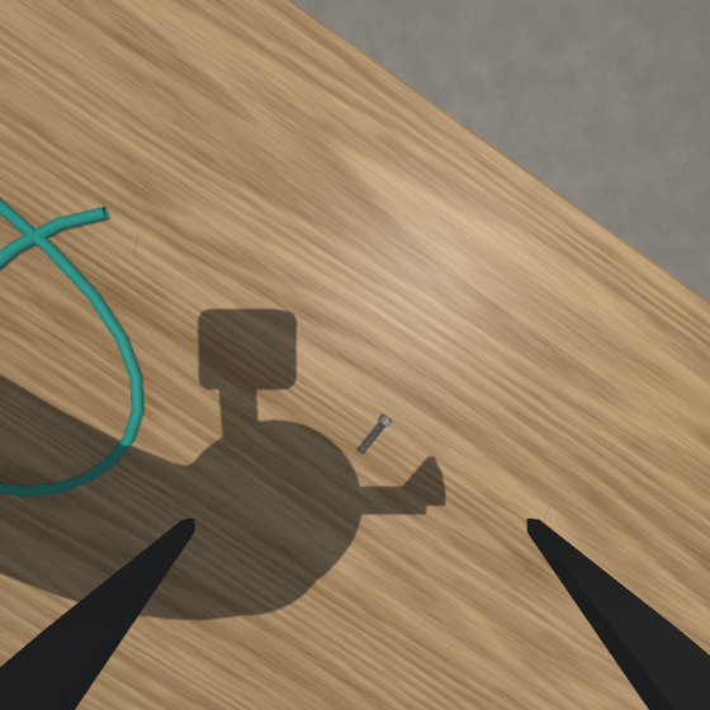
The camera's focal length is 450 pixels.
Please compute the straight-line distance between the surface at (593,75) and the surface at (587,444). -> 113.7 cm
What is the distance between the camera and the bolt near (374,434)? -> 23 cm
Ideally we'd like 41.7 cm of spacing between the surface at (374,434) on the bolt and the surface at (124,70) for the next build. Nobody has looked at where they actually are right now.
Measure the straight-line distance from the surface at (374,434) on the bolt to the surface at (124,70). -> 21.6 cm
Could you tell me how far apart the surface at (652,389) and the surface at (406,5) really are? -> 113.2 cm
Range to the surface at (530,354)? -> 22.9 cm
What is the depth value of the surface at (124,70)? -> 21.6 cm
